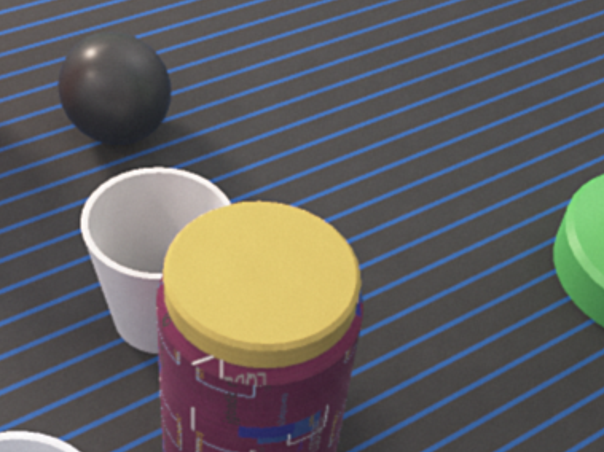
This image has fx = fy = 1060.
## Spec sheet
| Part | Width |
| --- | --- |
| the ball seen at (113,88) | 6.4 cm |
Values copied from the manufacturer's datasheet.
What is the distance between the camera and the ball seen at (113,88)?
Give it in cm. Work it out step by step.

Real span ≈ 6.4 cm (your figure)
Edge pixels: (58, 88), (169, 88)
Span in pixels = 169 - 58 = 111 px
Depth = focal length * real span / span in pixels = 1060 * 6.4 / 111 = 61.1 cm
